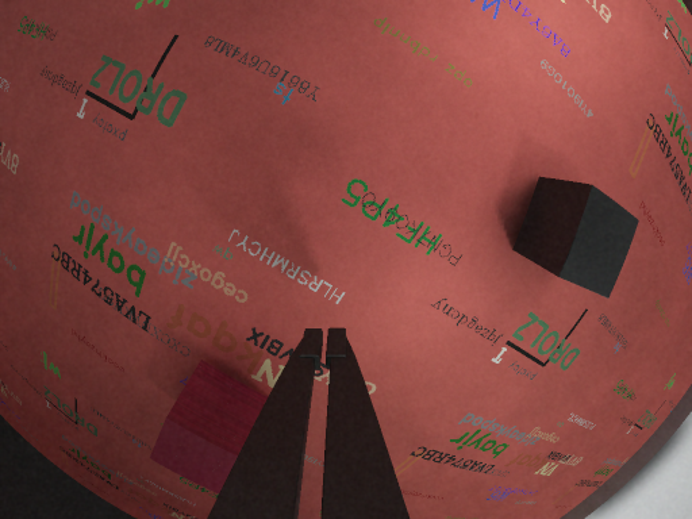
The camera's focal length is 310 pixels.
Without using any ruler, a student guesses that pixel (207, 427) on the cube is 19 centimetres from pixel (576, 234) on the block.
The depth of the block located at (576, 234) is 11.3 centimetres.
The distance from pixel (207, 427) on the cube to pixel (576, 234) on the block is 20.6 centimetres.
